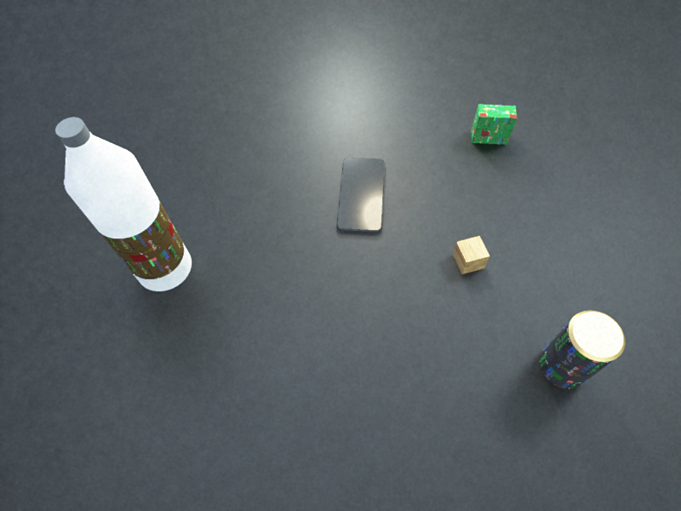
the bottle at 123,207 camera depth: 61.5 centimetres
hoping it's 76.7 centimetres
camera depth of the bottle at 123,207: 61.5 centimetres
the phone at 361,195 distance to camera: 86.7 centimetres
